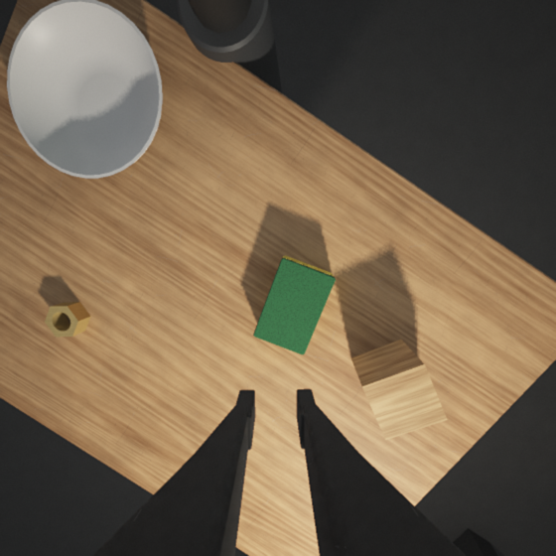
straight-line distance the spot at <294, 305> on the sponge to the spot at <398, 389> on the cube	13.1 cm
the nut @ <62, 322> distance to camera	34.8 cm
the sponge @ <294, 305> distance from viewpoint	29.4 cm
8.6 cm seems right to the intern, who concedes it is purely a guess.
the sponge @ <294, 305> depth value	29.4 cm
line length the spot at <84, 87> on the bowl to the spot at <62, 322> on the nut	27.5 cm
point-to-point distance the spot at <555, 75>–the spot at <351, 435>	145.9 cm
